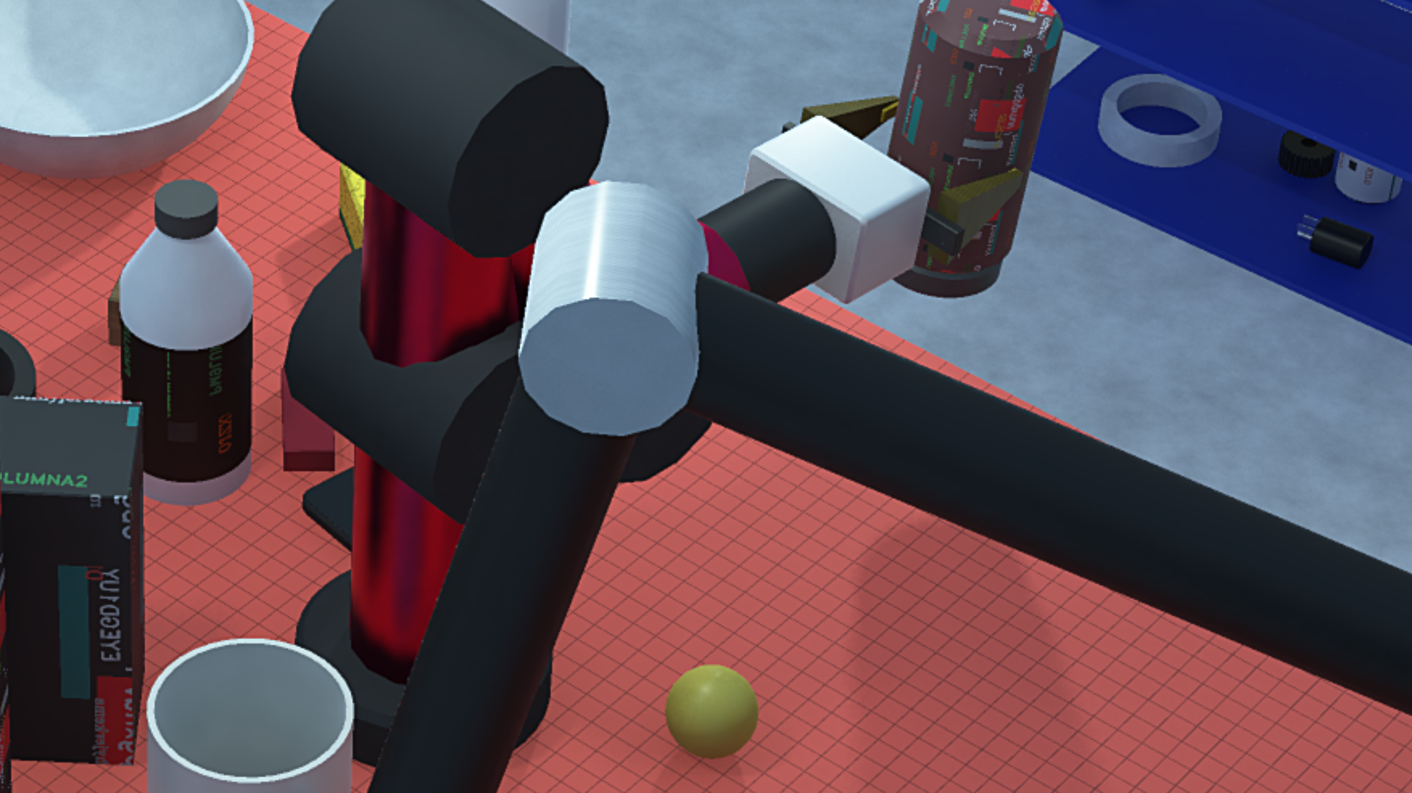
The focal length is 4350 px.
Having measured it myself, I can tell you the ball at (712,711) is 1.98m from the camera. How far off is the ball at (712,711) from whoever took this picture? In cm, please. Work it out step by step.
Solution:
Depth = 198.0 cm (given)
So the depth is 198.0 cm.
